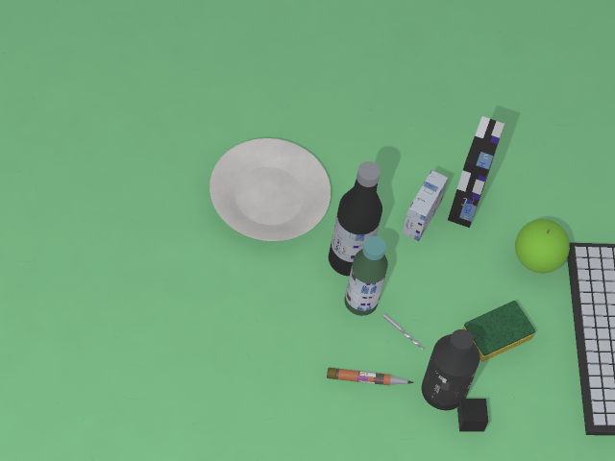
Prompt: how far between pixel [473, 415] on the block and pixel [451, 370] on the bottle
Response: 0.09 metres

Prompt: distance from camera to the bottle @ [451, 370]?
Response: 2.55 metres

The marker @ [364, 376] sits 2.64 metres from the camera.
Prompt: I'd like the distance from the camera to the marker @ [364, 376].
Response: 2.64 metres

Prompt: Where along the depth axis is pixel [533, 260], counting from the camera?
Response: 2.72 metres

